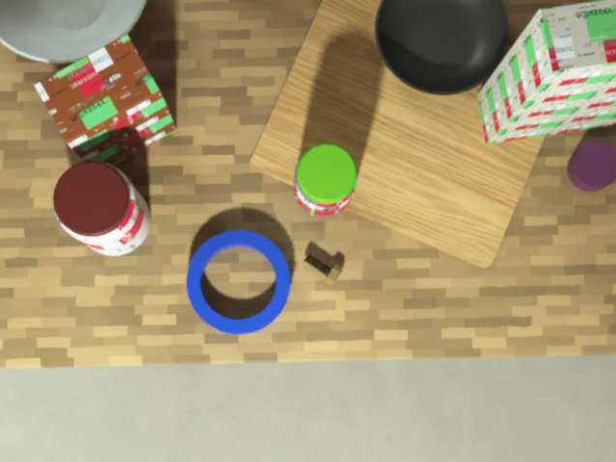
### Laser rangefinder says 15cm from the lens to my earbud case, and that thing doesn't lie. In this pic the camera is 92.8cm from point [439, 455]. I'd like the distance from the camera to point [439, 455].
92.8cm

